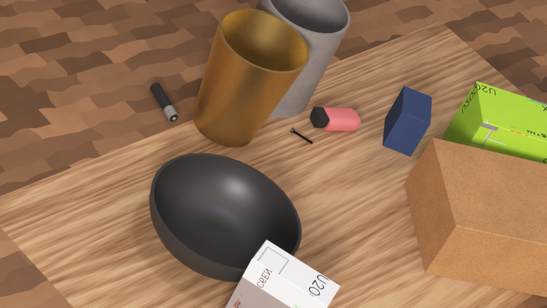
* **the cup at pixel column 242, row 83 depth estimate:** 1.35 m.
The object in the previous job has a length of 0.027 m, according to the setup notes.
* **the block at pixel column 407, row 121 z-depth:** 1.49 m.
